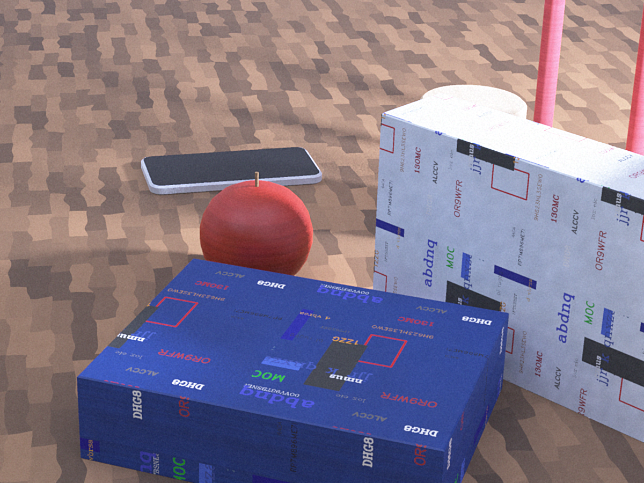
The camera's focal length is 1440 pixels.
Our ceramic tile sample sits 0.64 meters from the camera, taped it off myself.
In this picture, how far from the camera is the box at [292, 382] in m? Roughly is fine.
about 0.78 meters

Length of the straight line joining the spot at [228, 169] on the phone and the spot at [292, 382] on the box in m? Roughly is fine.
about 0.43 meters

